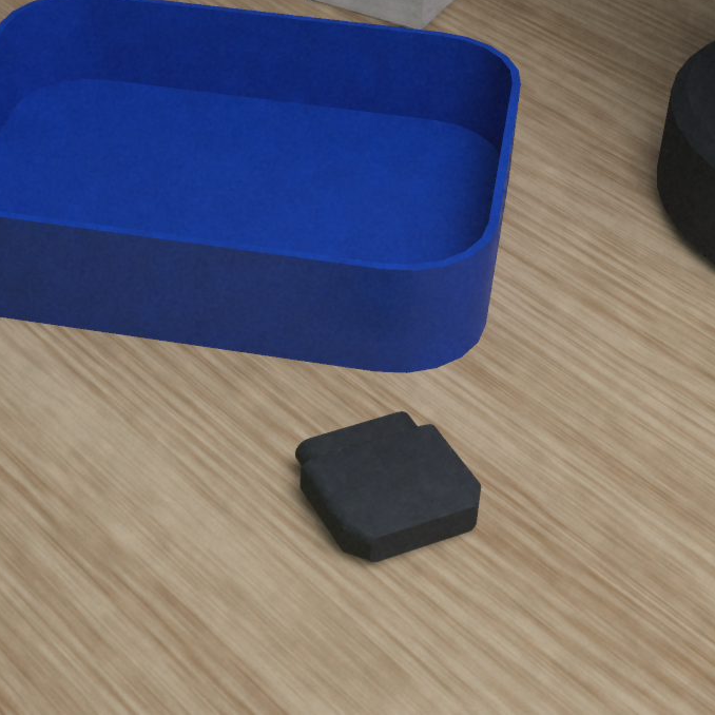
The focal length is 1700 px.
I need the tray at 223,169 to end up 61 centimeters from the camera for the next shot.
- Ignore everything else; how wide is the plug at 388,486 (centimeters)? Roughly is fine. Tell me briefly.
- The plug at 388,486: about 4 centimeters.
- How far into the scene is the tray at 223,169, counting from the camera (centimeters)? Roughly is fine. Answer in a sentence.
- The camera is 51 centimeters from the tray at 223,169.
